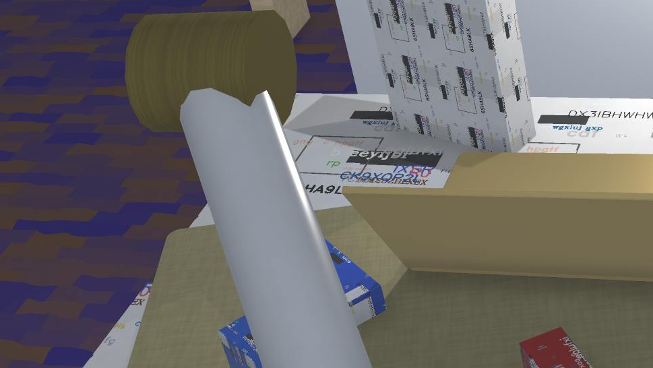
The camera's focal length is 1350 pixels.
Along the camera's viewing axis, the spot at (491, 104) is 1.71 metres out.
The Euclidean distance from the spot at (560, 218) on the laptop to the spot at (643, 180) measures 0.3 metres.
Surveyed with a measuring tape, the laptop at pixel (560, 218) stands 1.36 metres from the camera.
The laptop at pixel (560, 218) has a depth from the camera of 1.36 metres.
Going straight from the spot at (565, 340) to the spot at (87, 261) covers 1.7 metres.
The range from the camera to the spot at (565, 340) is 1.37 metres.
